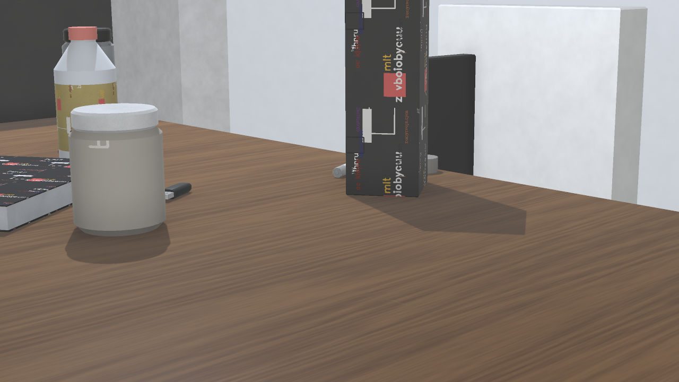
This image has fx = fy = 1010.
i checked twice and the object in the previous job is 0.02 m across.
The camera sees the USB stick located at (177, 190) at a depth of 0.92 m.
